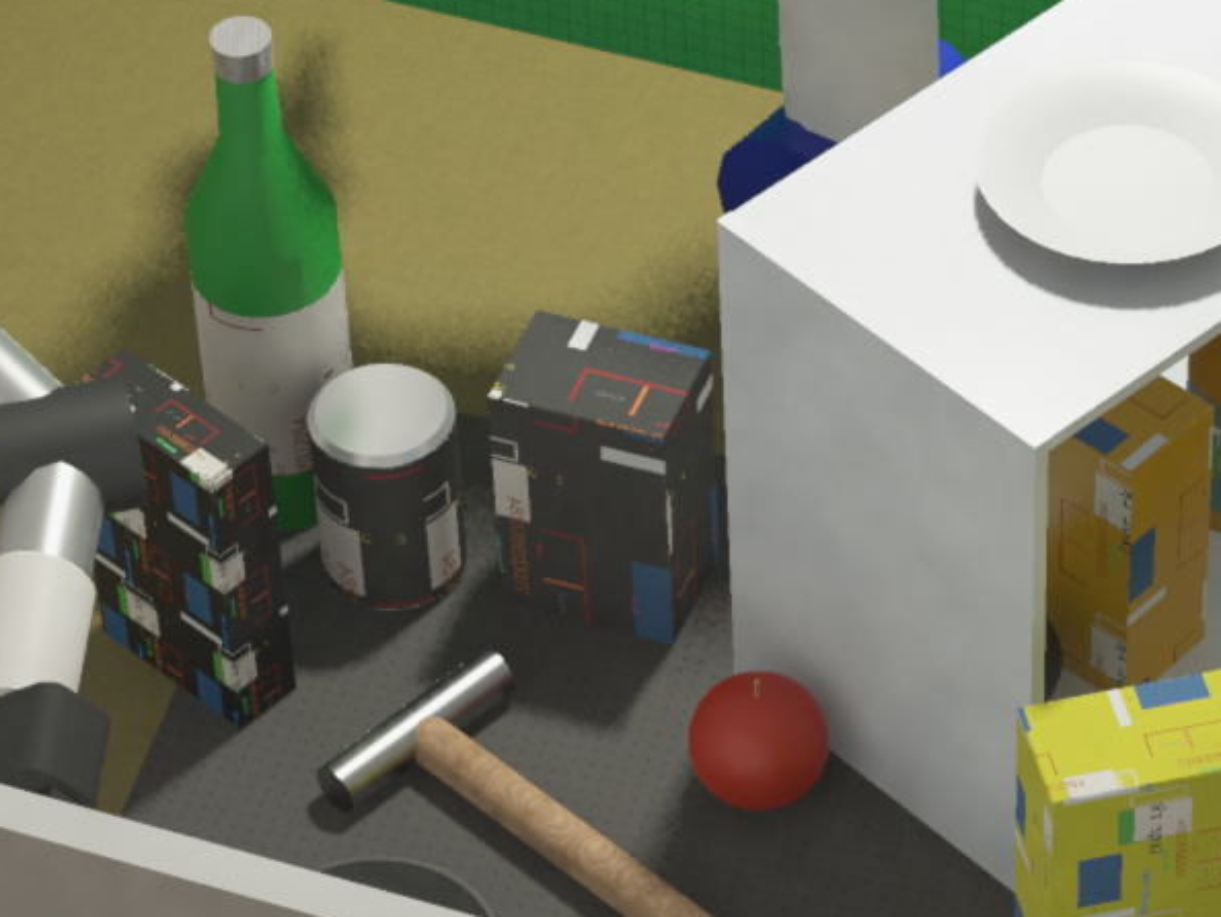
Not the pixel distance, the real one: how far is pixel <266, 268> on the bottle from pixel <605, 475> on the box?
roughly 0.6 ft

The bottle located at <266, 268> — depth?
roughly 9.5 ft

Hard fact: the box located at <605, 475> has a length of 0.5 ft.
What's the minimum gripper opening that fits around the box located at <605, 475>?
roughly 0.3 ft

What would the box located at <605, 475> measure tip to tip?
0.5 ft

